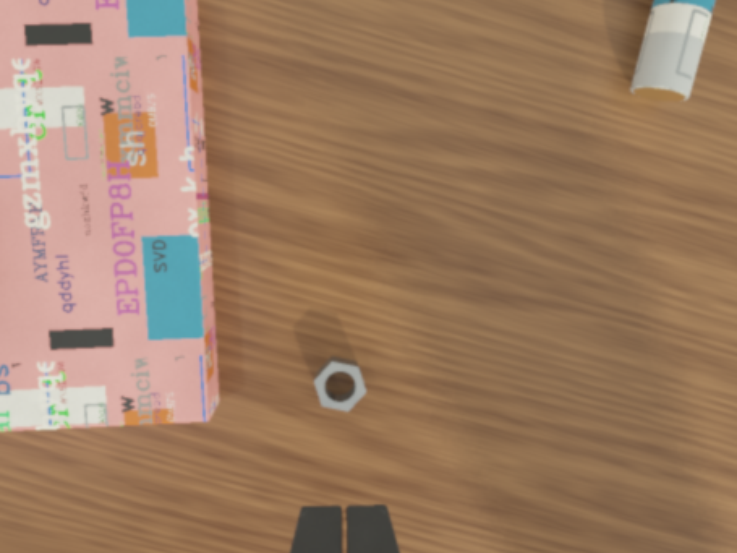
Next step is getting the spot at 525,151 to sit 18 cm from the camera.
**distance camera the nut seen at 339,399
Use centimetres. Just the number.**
23

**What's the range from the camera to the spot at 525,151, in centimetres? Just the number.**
23

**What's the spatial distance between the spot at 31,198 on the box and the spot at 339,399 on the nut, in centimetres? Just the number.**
11.9

